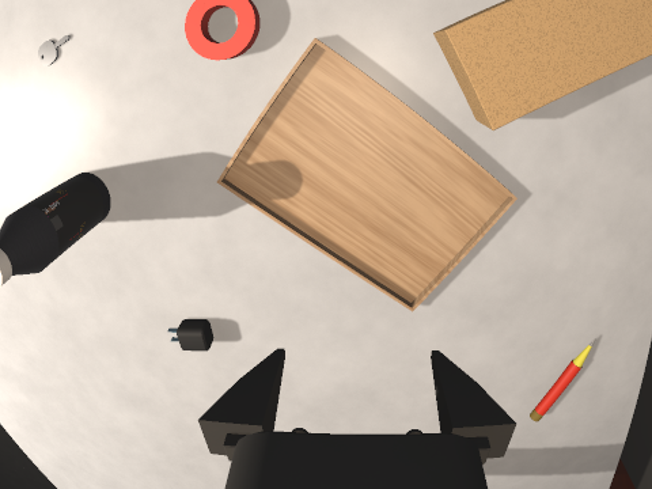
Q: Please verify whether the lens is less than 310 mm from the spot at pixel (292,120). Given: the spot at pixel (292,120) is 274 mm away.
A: Yes
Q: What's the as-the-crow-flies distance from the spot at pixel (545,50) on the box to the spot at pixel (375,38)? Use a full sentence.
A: Going straight from the spot at pixel (545,50) on the box to the spot at pixel (375,38) covers 105 mm.
